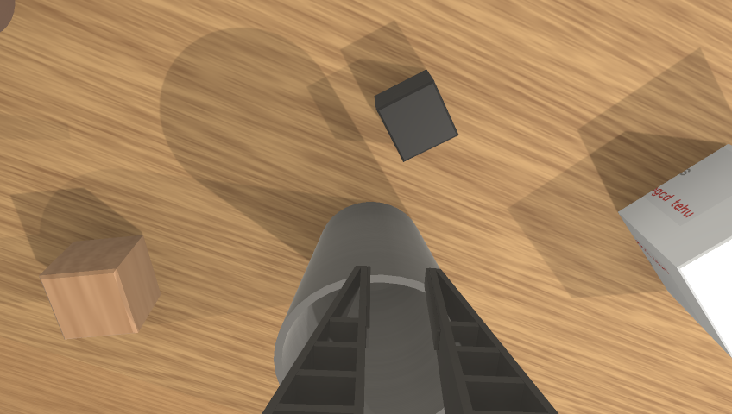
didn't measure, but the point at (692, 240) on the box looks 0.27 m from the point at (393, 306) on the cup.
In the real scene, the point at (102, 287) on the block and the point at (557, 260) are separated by 0.22 m, point to point.
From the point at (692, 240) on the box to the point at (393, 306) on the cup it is 0.14 m.
